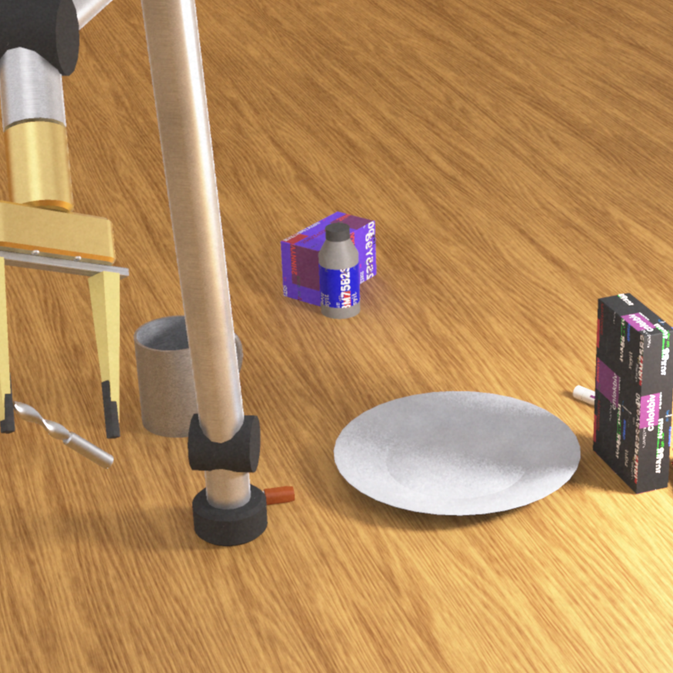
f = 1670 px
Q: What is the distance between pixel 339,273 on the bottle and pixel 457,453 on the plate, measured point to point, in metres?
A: around 0.368 m
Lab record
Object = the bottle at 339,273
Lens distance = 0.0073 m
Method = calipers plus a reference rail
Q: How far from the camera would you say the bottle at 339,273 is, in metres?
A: About 2.033 m, going by the photo. Is 0.0073 m a typo?
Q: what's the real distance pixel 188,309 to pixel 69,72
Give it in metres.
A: around 0.372 m
